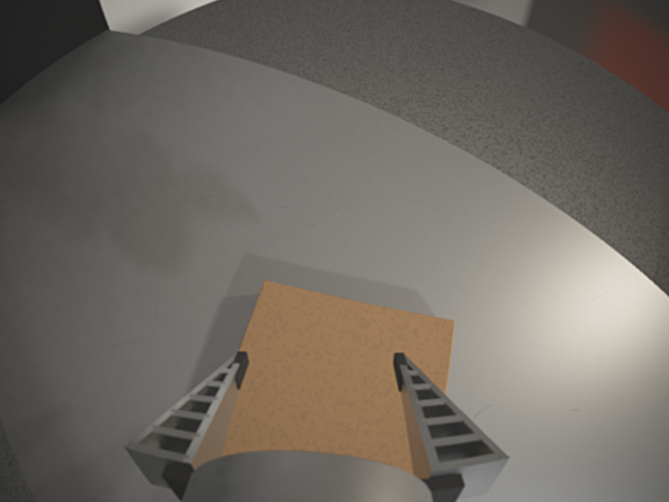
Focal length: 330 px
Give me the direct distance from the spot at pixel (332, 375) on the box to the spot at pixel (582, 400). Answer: 234 mm.
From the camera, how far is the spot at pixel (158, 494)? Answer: 186 mm.
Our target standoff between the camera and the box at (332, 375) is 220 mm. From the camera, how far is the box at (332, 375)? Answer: 221 mm.
